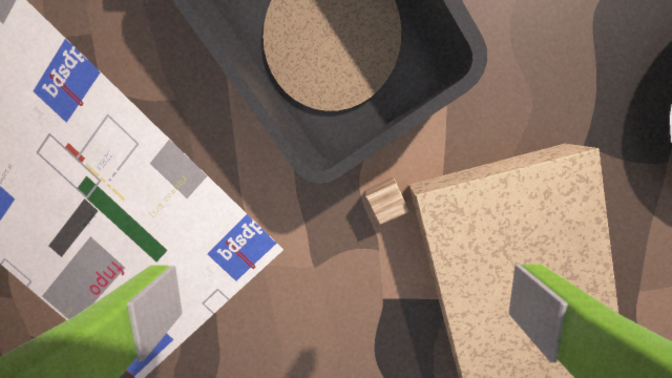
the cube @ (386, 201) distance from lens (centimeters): 19
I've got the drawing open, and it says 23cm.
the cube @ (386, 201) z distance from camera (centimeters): 23
